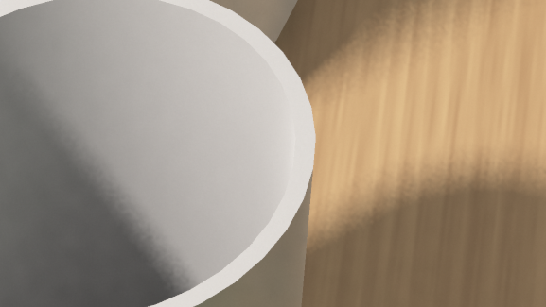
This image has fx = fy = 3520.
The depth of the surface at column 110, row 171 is 0.571 meters.
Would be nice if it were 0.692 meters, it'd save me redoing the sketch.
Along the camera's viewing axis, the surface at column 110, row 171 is 0.571 meters out.
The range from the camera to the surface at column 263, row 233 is 0.512 meters.
